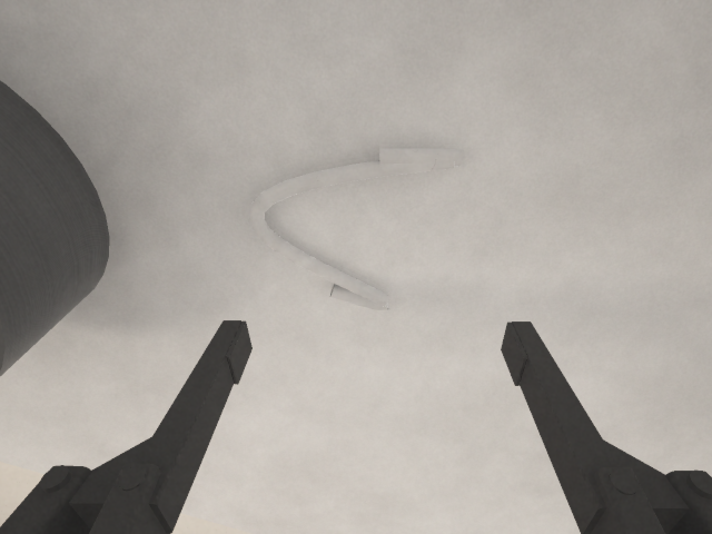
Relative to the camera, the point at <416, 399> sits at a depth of 18.6cm.
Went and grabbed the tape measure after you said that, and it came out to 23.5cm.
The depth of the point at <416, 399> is 23.5cm.
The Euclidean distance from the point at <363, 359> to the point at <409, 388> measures 3.8cm.
